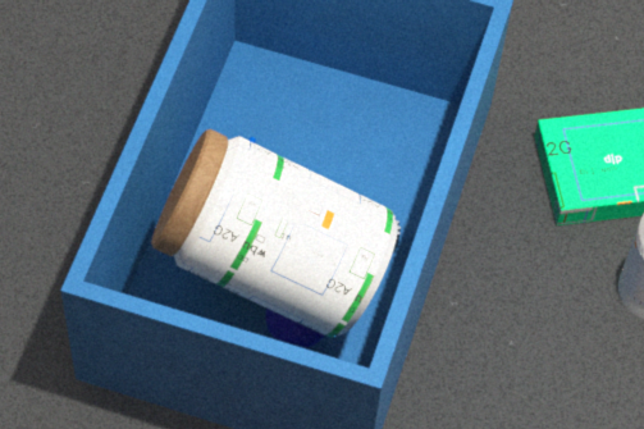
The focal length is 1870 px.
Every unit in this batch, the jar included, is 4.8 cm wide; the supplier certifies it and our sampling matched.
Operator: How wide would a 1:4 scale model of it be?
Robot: It works out to 1.2 cm.
